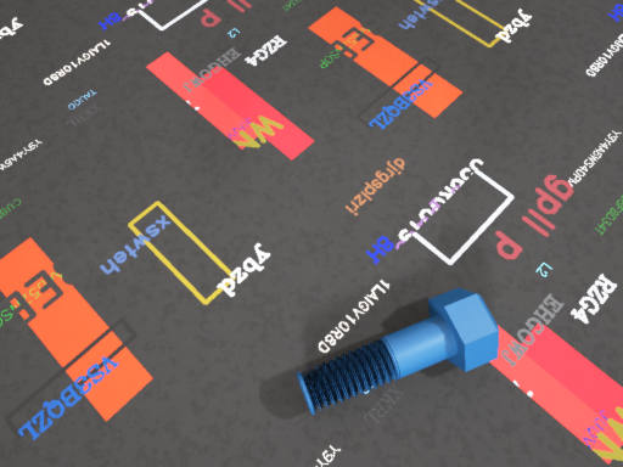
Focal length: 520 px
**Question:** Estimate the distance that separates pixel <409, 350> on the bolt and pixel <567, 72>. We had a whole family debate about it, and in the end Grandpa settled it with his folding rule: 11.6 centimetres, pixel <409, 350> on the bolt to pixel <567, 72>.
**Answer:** 11.6 centimetres

